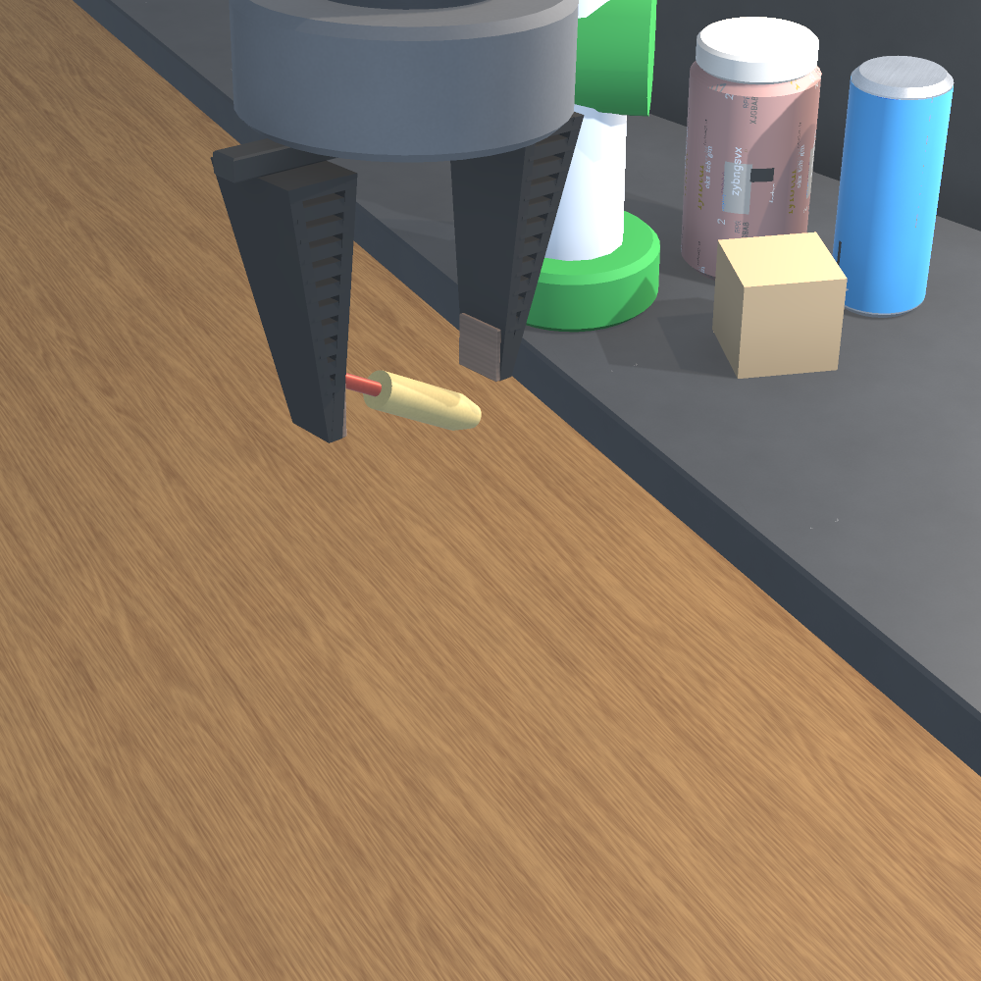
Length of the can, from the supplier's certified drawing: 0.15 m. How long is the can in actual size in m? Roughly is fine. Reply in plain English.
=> 0.15 m end to end.
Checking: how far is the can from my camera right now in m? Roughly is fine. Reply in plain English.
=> That's 1.04 m.
